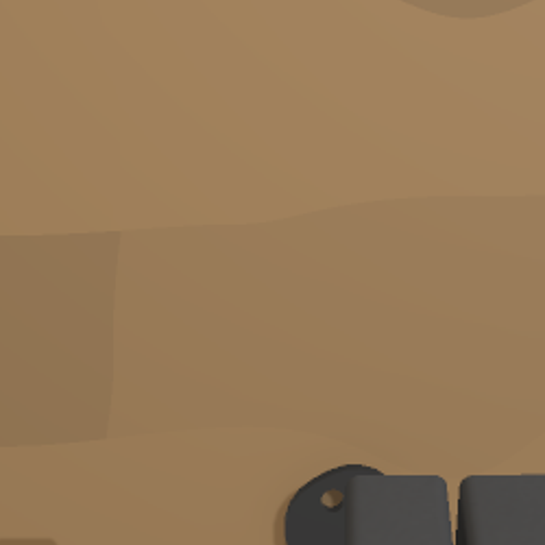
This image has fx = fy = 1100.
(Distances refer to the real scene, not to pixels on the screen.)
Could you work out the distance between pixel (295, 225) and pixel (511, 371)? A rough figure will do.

0.04 meters.

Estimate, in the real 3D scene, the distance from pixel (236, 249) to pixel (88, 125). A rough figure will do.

0.03 meters.

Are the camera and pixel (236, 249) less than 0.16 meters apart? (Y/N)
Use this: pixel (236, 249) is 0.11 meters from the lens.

Y.

